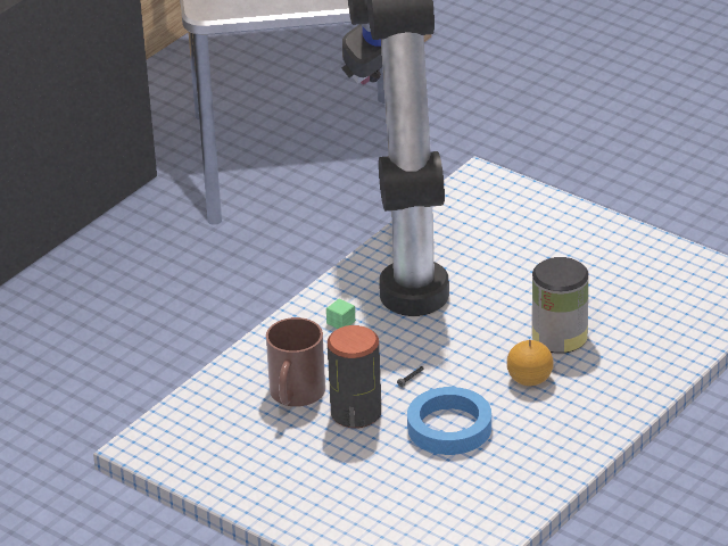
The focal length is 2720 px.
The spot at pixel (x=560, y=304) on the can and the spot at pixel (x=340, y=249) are 1.7 meters apart.
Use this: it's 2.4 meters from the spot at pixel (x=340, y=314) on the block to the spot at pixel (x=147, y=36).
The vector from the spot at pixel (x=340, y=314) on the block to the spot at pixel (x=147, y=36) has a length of 2.4 meters.
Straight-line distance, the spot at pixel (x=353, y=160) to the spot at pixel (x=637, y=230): 1.8 meters.
